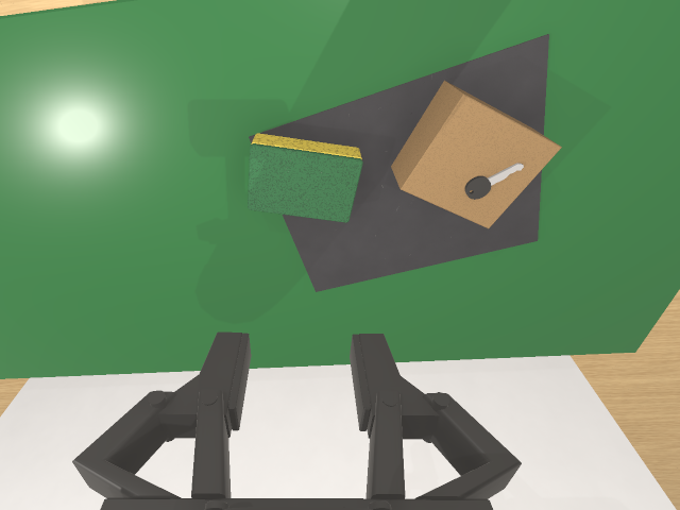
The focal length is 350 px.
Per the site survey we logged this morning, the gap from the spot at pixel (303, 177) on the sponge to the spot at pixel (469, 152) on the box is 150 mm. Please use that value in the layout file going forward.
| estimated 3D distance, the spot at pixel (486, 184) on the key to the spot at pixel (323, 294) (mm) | 250 |
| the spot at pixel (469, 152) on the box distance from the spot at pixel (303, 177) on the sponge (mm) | 150 |
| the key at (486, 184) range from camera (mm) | 334 |
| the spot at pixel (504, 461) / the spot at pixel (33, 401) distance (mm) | 977 |
